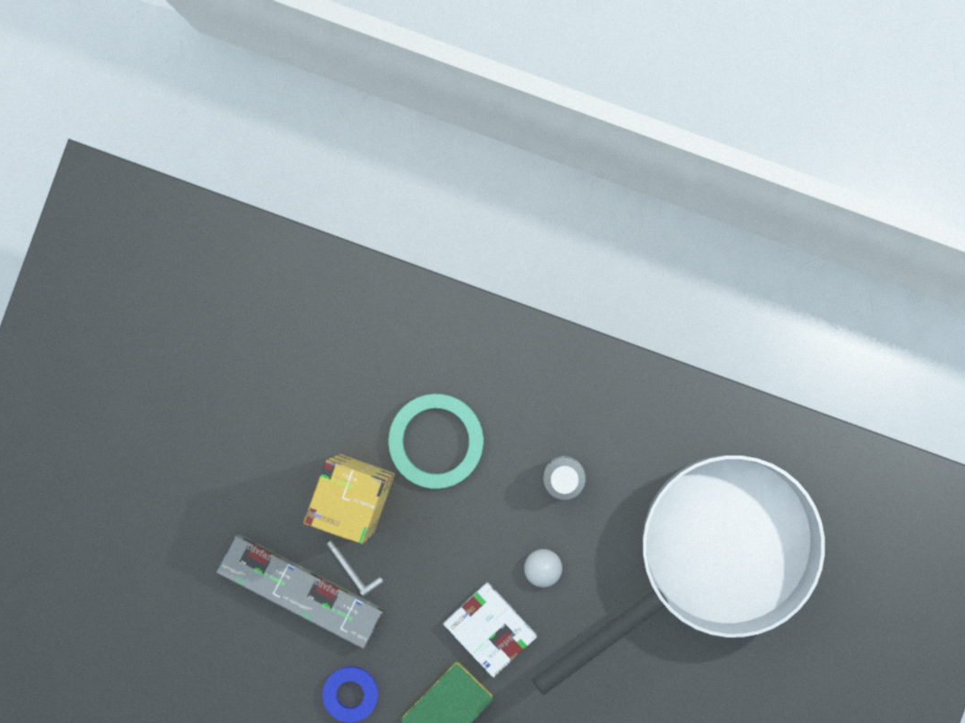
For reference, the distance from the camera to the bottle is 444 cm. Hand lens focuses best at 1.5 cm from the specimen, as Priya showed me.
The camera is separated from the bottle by 444 cm.
